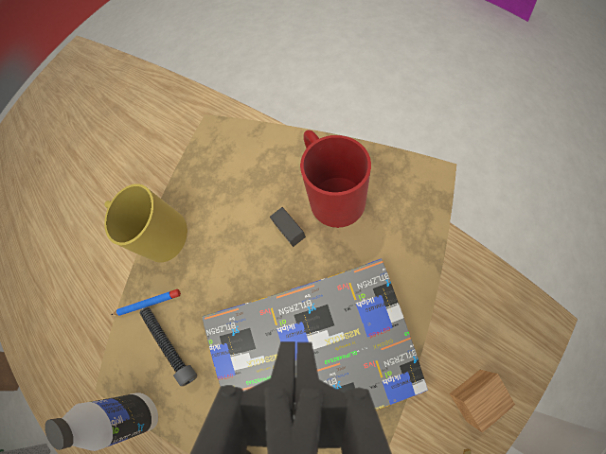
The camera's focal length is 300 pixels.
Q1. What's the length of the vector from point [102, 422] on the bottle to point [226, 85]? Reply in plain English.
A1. Around 168 centimeters.

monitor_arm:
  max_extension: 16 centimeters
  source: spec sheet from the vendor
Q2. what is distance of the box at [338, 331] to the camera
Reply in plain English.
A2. 28.3 centimeters, roughly.

